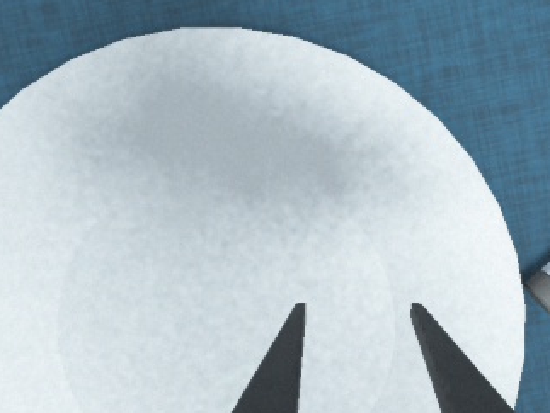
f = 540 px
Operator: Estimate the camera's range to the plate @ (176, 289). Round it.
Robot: approx. 25 cm
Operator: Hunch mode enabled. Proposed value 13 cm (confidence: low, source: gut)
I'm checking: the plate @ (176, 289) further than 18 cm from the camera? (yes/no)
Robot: yes
